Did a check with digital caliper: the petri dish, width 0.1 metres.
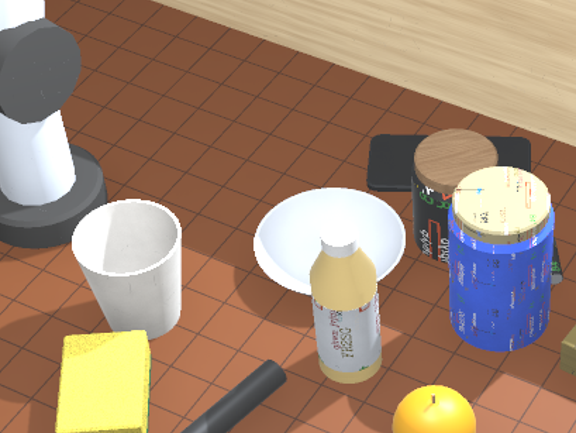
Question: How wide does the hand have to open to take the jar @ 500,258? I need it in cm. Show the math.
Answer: Depth ≈ 134.9 cm
Opposite edges: (449, 258), (551, 258)
Size in pixels = 551 - 449 = 102 px
Focal length ≈ 1630 px
Real size = depth · size in pixels / focal length = 134.9 · 102 / 1630 = 8.4 cm
